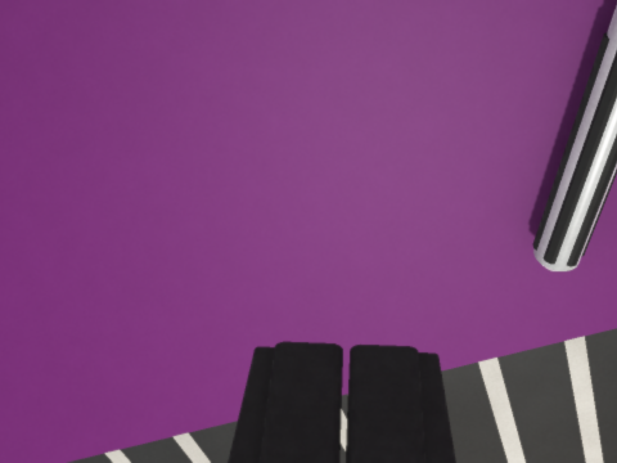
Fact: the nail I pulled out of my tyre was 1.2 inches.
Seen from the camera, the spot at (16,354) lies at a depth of 9.2 inches.
